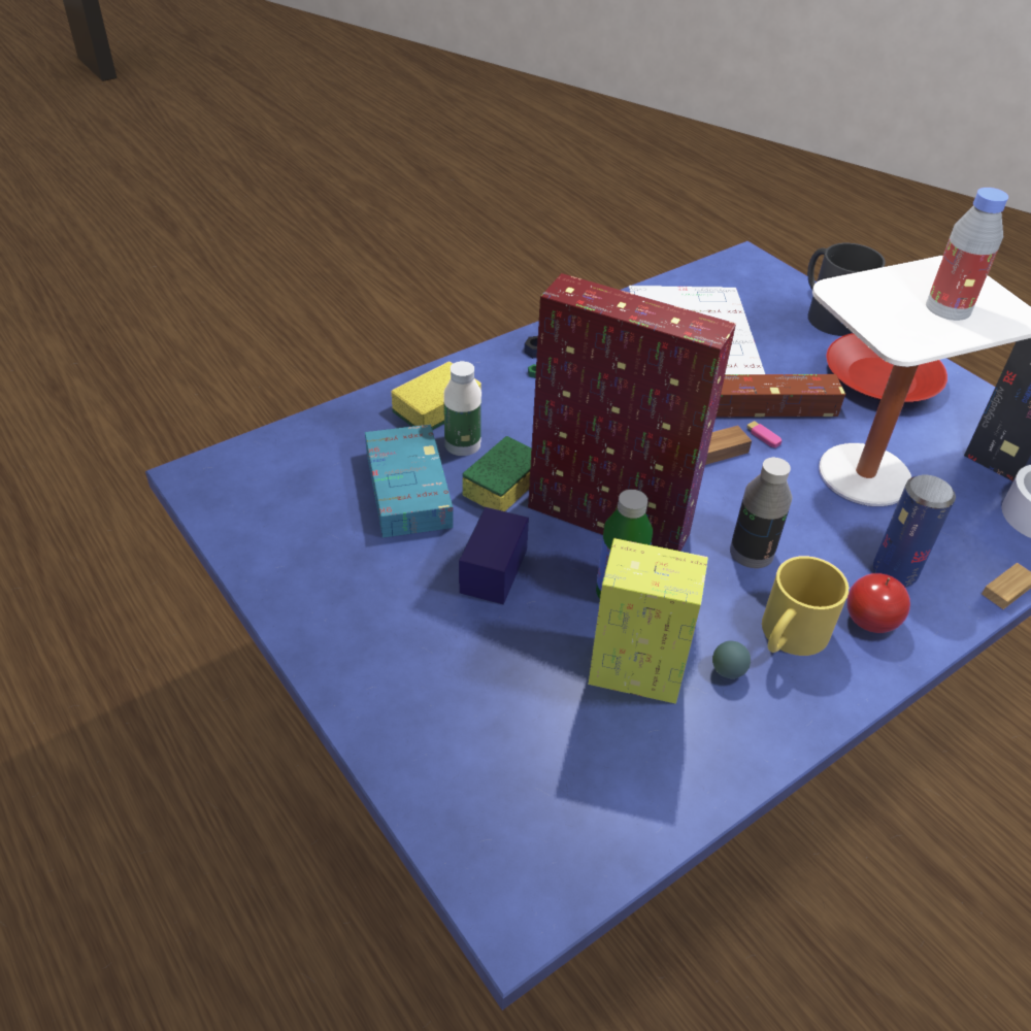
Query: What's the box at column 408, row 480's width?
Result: 8.7 cm
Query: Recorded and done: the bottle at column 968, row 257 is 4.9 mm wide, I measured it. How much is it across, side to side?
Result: I think there's been a mix-up: it looks like 4.9 cm, not 4.9 mm.
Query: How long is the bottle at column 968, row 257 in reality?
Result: 14.1 cm
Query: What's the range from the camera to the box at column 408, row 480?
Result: 121.1 cm
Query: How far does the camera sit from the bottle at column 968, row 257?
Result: 104.6 cm
